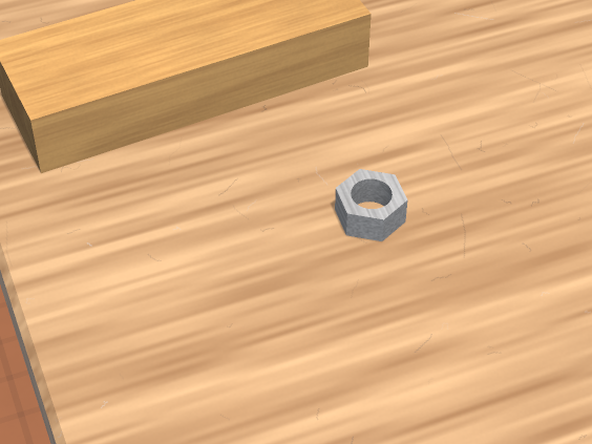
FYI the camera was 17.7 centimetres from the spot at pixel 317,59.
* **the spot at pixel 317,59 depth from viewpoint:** 17.7 centimetres
